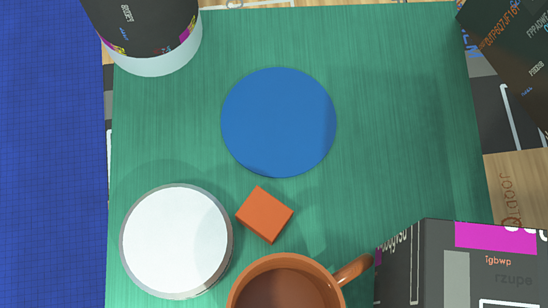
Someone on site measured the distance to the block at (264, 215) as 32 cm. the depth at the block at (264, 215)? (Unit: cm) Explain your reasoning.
Depth = 32.0 cm (your figure)
Answer: 32.0 cm
